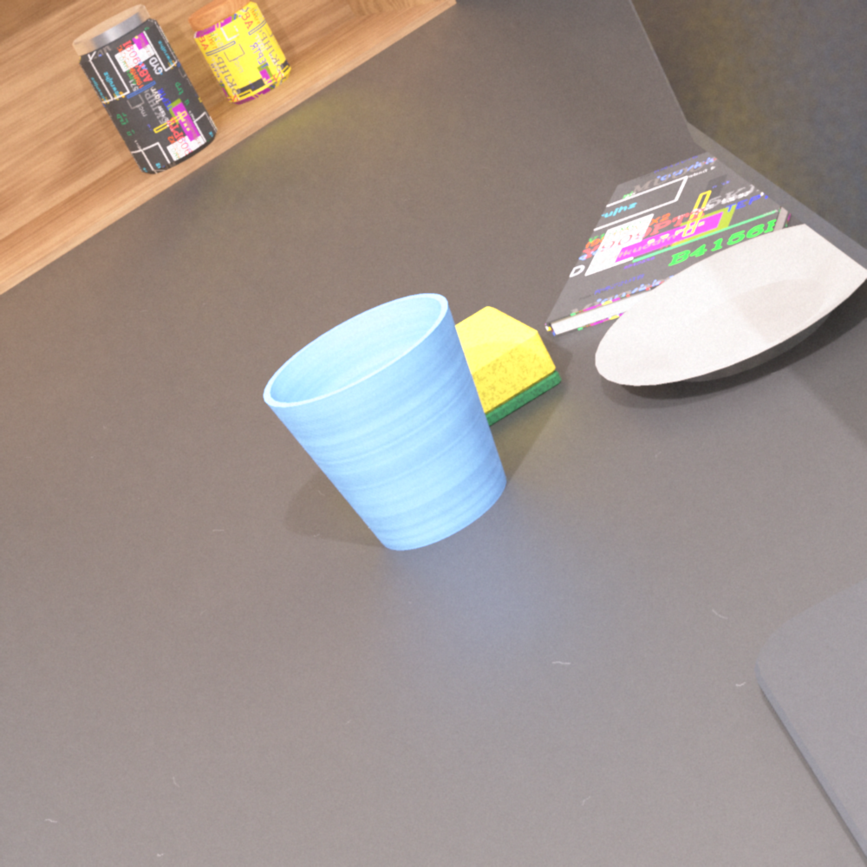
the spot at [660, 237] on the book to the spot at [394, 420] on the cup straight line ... 0.27 meters.
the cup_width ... 0.08 meters.
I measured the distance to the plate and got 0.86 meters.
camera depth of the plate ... 0.86 meters.
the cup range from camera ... 0.77 meters.
